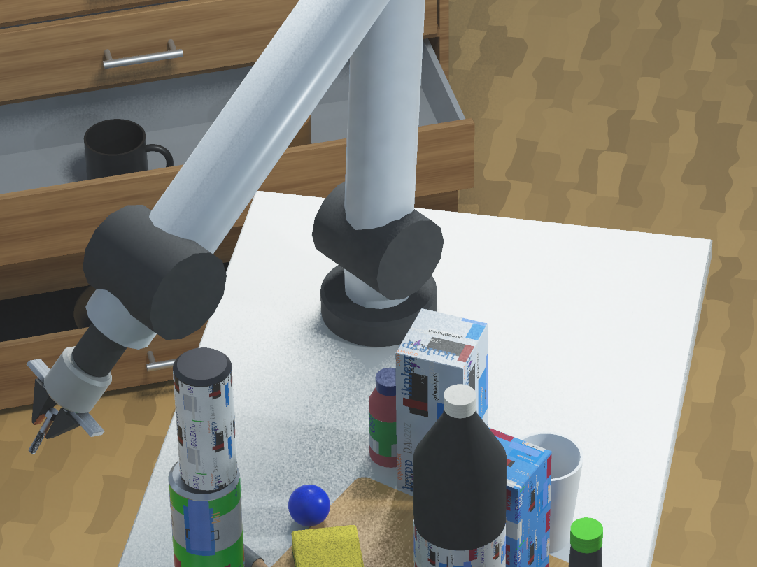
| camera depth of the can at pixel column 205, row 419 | 3.08 meters |
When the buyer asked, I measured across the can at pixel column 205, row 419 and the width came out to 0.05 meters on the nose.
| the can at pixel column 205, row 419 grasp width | 0.05 meters |
